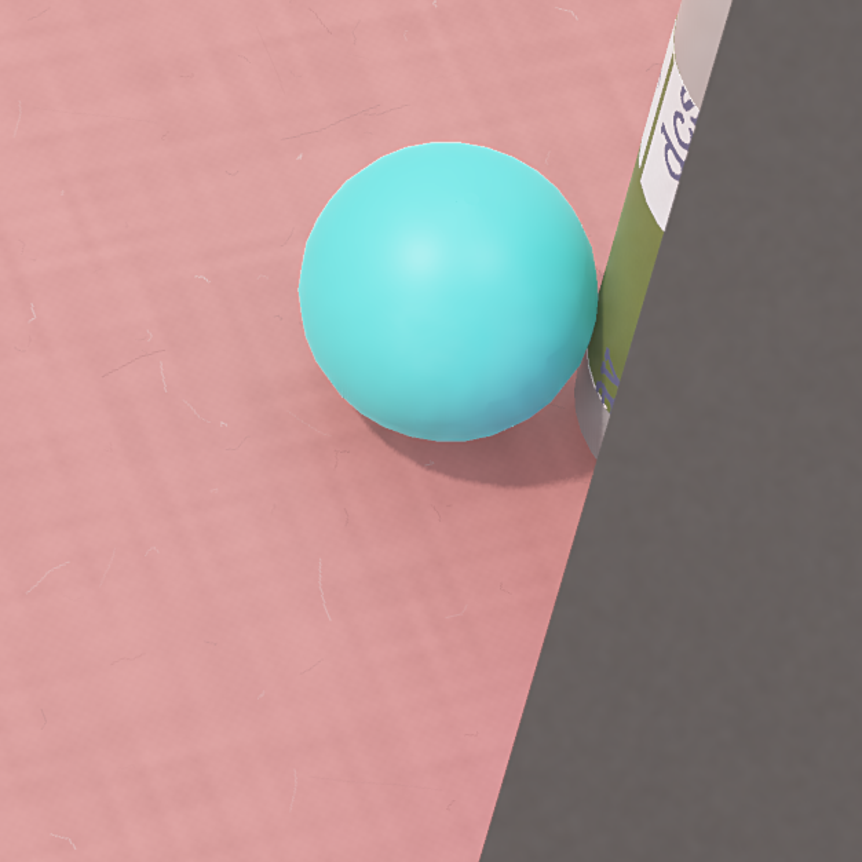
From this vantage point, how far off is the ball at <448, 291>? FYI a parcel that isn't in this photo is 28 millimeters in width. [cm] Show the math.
True span ≈ 5.6 cm
Endpoints: (301, 267), (595, 316)
Span in pixels = √((595 − 301)² + (316 − 267)²) = 298 px
Focal length ≈ 5240 px
Depth = focal length × true span ÷ span in pixels = 5240 × 5.6 ÷ 298 = 98.5 cm
